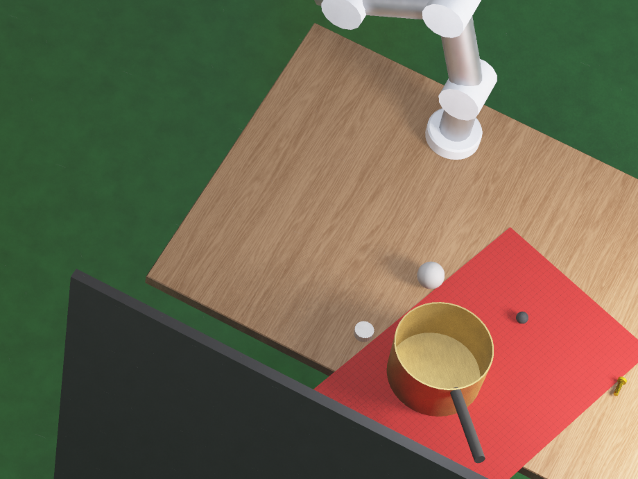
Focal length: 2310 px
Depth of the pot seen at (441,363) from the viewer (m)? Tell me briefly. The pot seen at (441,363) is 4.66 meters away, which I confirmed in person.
According to the information above, 4.66 meters.
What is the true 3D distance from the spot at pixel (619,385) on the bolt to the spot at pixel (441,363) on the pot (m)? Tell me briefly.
0.37 meters
